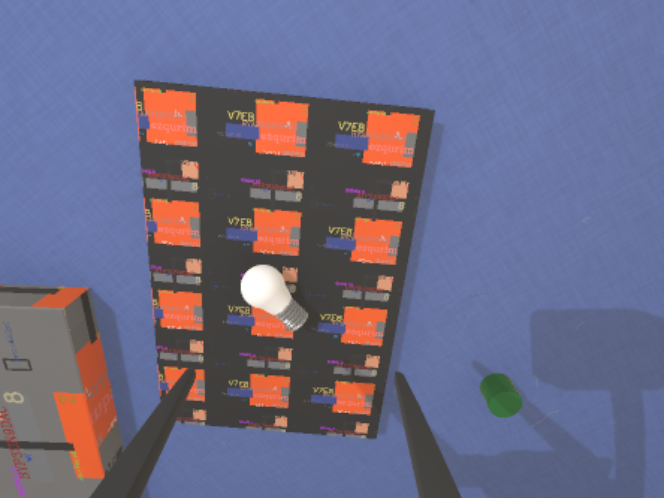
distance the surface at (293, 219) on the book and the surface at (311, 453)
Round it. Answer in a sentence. Going straight from the surface at (293, 219) on the book to the surface at (311, 453) covers 18 cm.
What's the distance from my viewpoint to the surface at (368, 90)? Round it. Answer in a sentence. Along the camera's viewing axis, the surface at (368, 90) is 20 cm out.
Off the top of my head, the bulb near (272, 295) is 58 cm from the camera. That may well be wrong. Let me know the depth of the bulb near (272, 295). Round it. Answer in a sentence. Along the camera's viewing axis, the bulb near (272, 295) is 21 cm out.
